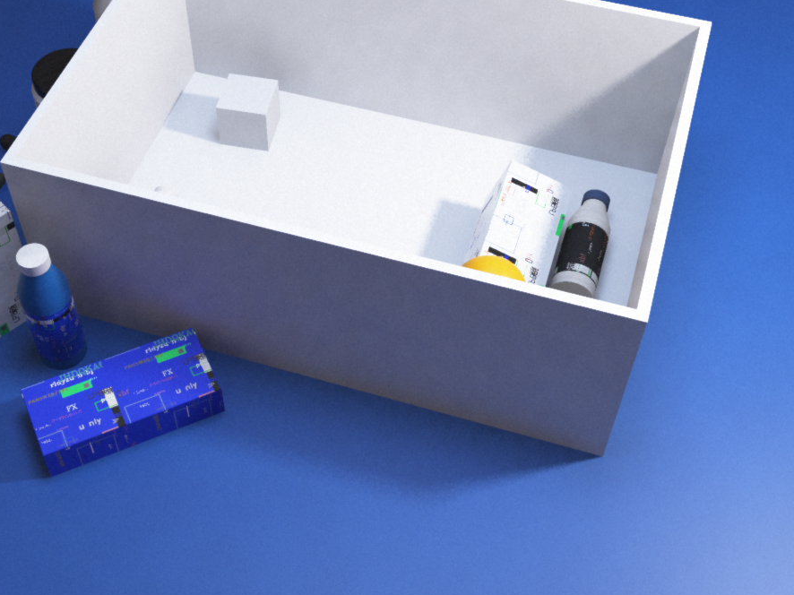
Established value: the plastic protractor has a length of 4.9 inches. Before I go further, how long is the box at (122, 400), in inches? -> About 7 inches.
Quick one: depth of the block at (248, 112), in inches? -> 54 inches from the camera.
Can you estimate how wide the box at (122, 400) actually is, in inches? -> Probably around 3.6 inches.
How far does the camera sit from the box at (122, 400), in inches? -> Somewhere near 45.6 inches.
